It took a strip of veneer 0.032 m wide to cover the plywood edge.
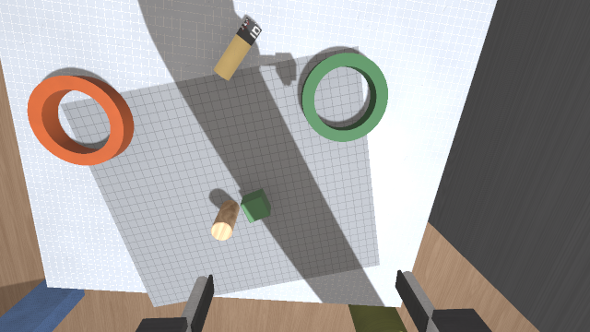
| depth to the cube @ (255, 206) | 0.354 m |
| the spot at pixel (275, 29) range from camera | 0.317 m |
